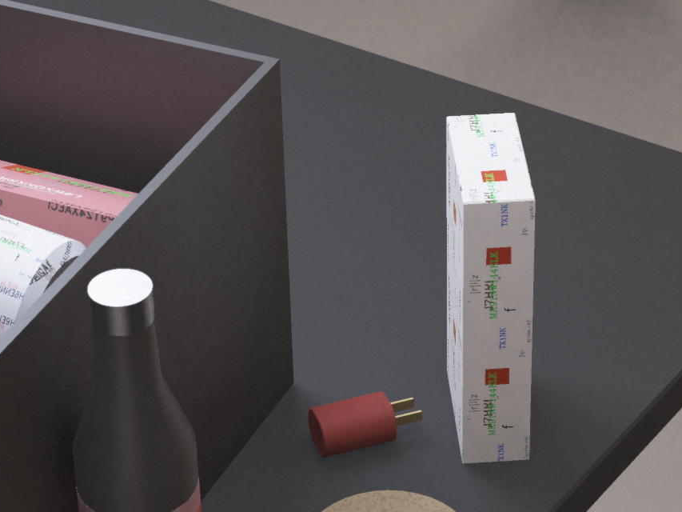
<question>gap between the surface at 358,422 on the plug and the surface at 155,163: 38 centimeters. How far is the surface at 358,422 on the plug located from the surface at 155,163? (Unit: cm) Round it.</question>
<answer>38 centimeters</answer>
